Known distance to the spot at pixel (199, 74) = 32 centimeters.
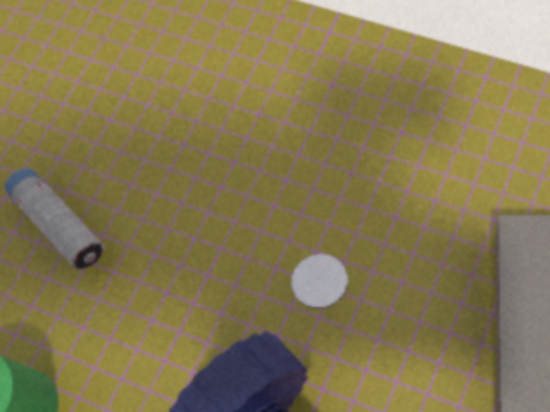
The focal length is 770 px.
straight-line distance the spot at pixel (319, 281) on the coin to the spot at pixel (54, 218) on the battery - 10 centimeters
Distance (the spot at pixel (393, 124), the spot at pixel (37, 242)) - 14 centimeters
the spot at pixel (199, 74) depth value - 32 centimeters
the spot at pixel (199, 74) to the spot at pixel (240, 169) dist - 5 centimeters
